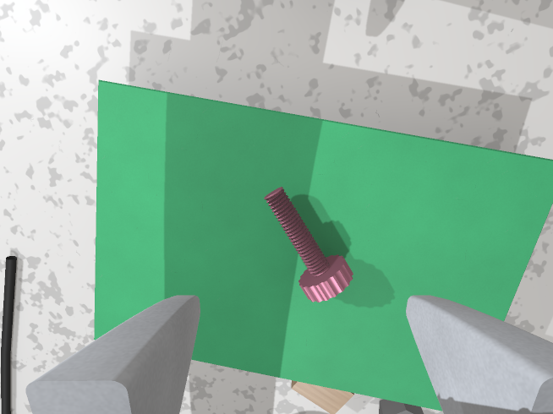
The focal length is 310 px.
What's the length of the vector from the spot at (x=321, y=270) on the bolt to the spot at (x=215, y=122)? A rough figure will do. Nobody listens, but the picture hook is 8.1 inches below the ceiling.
4 inches.
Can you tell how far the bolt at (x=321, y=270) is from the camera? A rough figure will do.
6 inches.
